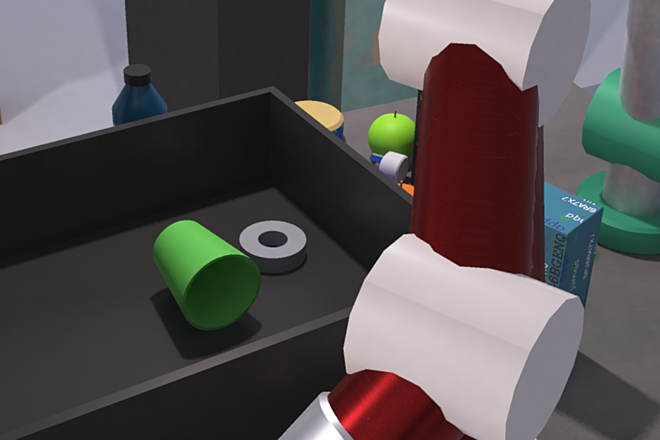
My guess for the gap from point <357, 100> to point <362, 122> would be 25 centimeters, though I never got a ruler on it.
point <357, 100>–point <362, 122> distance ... 125.4 centimeters
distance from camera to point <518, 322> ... 57.2 centimeters
